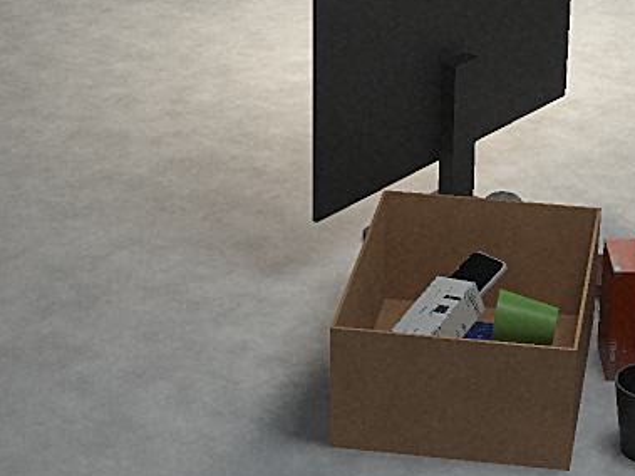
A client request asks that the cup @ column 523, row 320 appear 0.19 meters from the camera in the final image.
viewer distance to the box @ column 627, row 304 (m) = 2.73
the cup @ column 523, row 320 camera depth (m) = 2.67
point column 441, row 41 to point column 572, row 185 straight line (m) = 0.43
